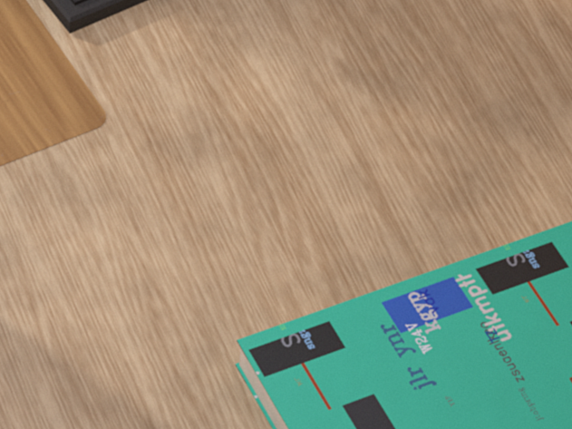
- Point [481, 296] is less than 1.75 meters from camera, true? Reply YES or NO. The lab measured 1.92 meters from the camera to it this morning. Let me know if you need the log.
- NO
